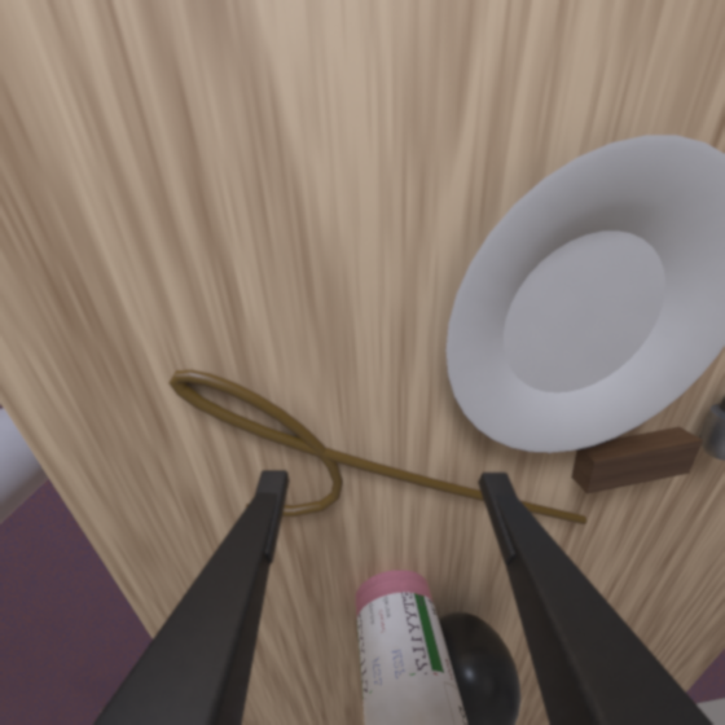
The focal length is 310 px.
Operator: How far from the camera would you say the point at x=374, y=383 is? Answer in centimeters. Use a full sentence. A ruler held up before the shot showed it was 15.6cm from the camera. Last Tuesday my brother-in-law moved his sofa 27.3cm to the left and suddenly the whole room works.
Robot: Seen from the camera, the point at x=374, y=383 lies at a depth of 15.6 centimeters.
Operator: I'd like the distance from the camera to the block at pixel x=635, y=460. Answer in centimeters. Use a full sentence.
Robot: In camera coordinates, the block at pixel x=635, y=460 has a depth of 18.1 centimeters.
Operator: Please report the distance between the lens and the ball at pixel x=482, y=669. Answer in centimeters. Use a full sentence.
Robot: The ball at pixel x=482, y=669 sits 20.2 centimeters from the camera.
